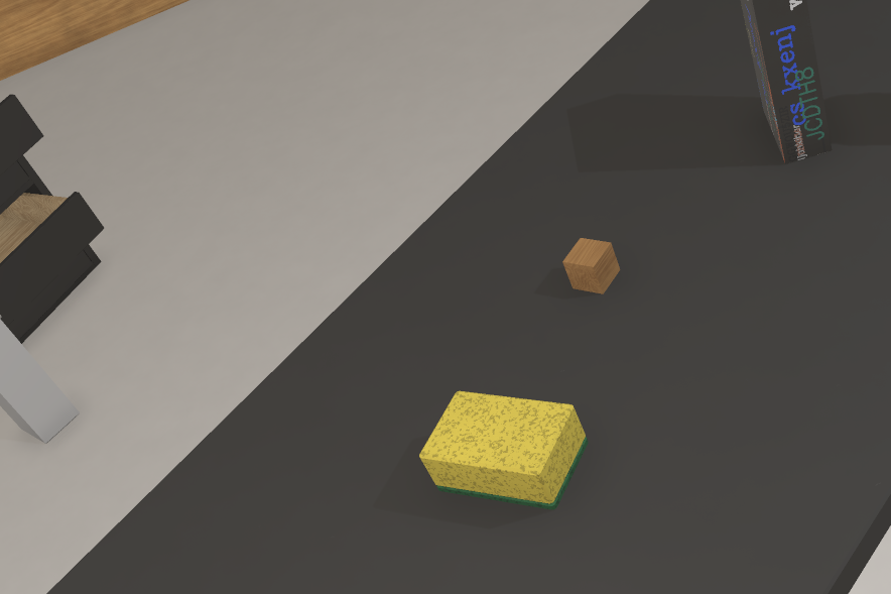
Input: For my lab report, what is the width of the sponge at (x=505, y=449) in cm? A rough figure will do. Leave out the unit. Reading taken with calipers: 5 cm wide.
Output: 5
